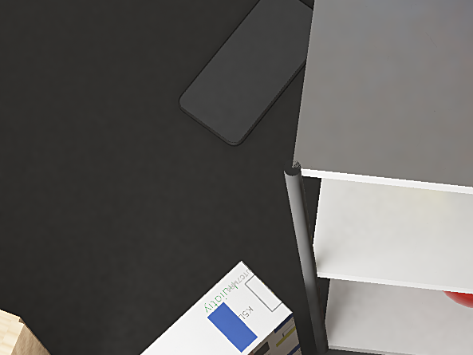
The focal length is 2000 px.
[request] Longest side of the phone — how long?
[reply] Probably 0.15 meters.
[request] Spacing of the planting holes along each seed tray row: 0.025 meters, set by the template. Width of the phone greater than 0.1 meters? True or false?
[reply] false
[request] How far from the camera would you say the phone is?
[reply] Around 1.82 meters.
